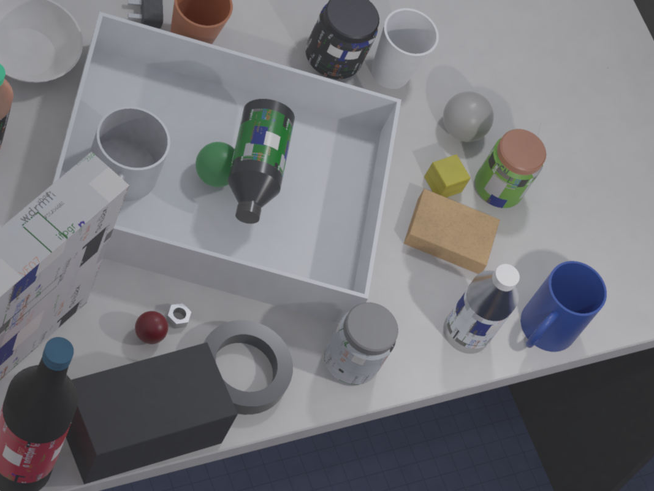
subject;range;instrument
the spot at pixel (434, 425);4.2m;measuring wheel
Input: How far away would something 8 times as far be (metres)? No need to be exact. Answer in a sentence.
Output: That would be 33.6m.
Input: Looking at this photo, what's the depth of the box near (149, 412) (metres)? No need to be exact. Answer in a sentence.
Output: The range from the camera to the box near (149, 412) is 2.8m.
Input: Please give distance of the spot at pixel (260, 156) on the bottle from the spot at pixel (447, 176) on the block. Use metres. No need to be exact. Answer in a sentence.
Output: The segment joining the spot at pixel (260, 156) on the bottle and the spot at pixel (447, 176) on the block has a length of 0.3m.
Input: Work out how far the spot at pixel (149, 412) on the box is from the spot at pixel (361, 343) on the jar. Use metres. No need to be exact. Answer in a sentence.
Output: As the crow flies, the spot at pixel (149, 412) on the box to the spot at pixel (361, 343) on the jar is 0.3m.
